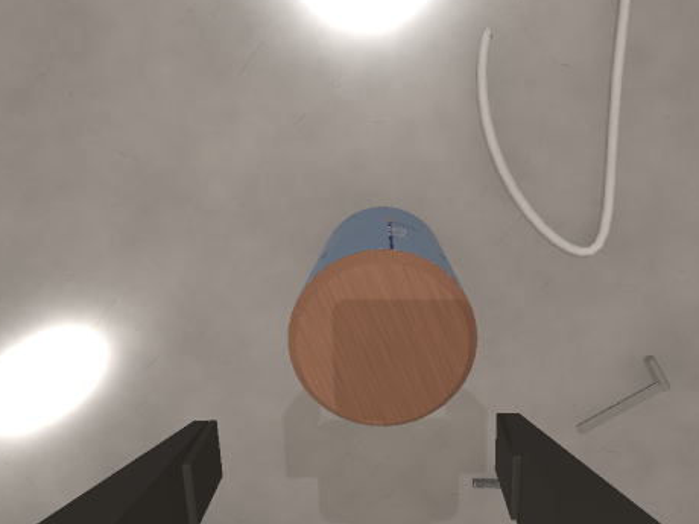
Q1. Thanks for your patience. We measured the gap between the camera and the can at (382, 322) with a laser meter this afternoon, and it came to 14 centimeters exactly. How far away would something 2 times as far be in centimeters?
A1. That comes to 28 cm.

